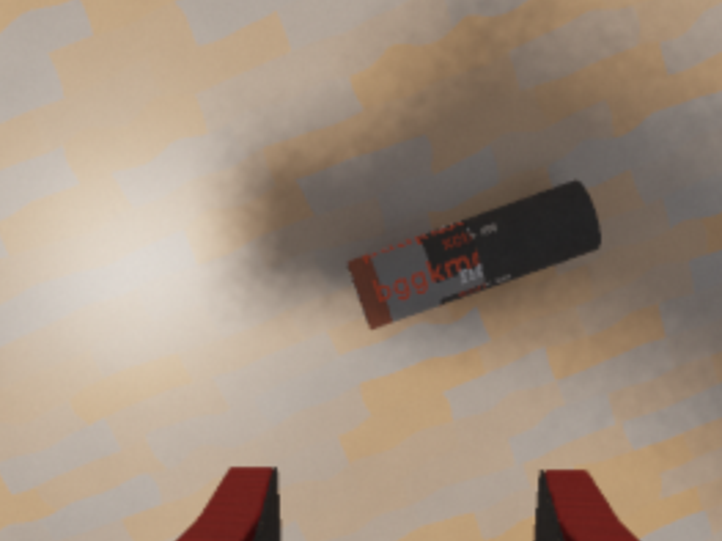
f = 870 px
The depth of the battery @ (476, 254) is 24 centimeters.
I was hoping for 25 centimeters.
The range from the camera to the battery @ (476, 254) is 24 centimeters.
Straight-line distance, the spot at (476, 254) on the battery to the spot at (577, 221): 3 centimeters.
